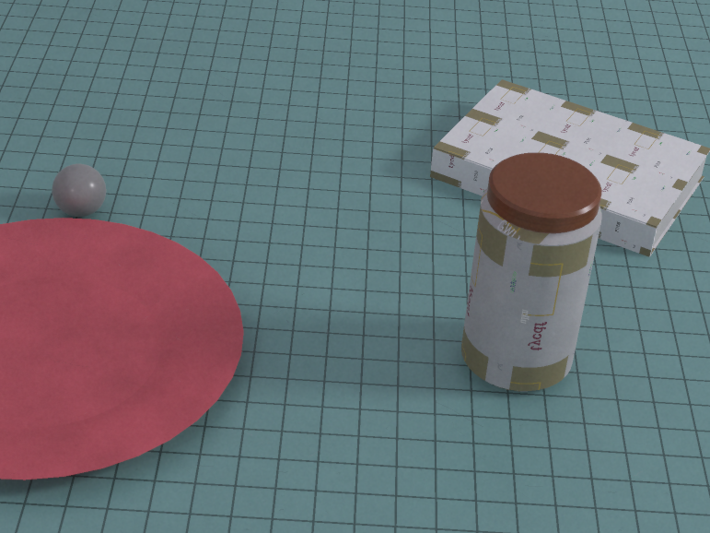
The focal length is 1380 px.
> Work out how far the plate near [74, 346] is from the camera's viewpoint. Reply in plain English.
The distance from the camera to the plate near [74, 346] is 929 millimeters.
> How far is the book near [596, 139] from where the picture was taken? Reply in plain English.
The book near [596, 139] sits 1122 millimeters from the camera.
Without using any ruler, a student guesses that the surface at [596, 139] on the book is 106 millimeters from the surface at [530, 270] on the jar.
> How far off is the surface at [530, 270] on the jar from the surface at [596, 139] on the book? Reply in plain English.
The distance from the surface at [596, 139] on the book to the surface at [530, 270] on the jar is 302 millimeters.
